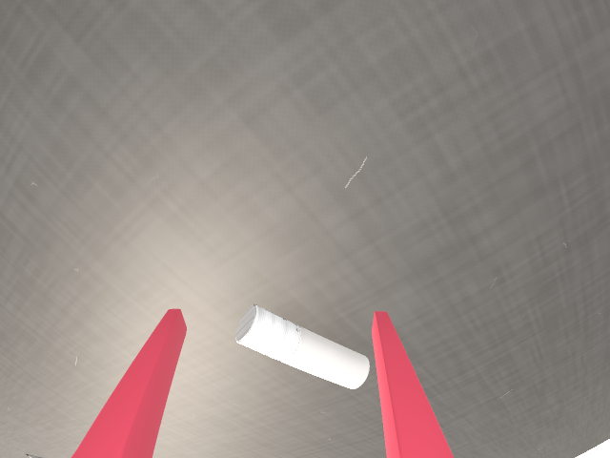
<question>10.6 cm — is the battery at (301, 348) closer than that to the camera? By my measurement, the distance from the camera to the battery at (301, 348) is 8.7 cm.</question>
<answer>Yep</answer>
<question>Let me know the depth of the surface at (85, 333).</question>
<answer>That's 10 cm.</answer>
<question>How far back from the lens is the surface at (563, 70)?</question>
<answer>It's 5.6 cm away.</answer>
